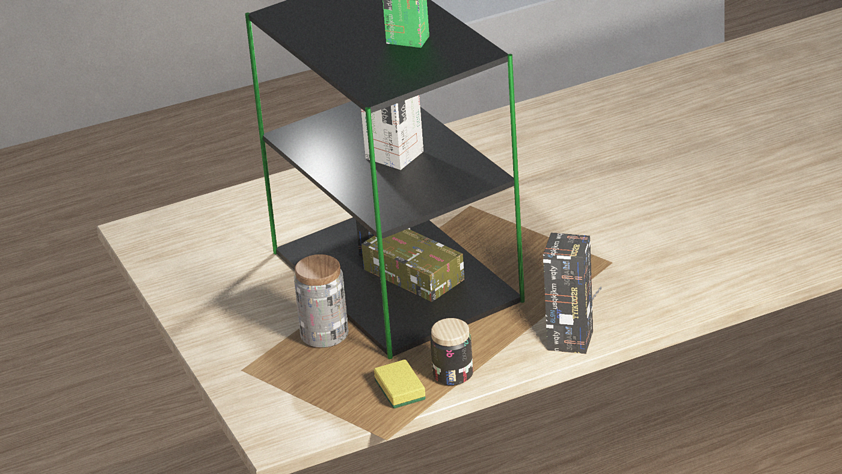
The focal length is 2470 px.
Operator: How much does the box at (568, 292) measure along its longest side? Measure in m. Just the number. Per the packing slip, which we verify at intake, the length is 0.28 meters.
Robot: 0.28
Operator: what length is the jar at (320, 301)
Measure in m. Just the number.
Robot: 0.22
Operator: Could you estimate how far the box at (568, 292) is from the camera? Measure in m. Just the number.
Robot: 5.49
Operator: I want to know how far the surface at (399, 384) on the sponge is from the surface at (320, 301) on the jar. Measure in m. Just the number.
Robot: 0.28
